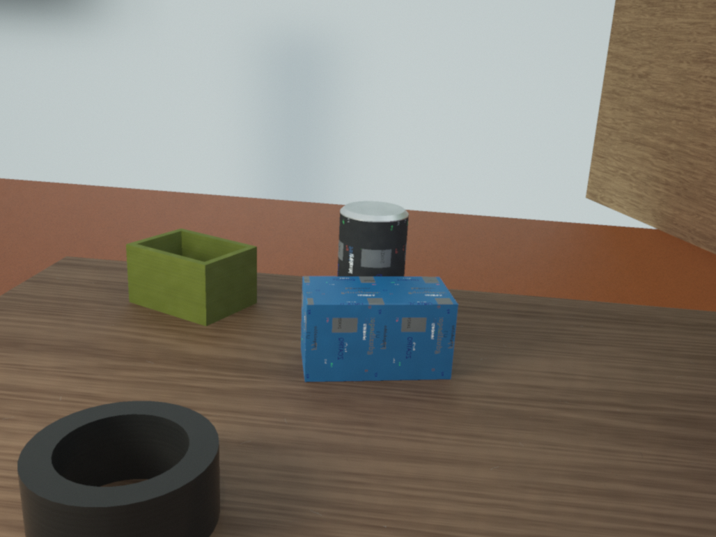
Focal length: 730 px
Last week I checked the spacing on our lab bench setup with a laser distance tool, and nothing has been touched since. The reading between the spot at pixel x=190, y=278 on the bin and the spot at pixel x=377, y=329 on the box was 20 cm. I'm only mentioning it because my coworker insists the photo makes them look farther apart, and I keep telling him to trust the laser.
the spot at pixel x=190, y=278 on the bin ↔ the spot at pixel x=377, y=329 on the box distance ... 20 cm
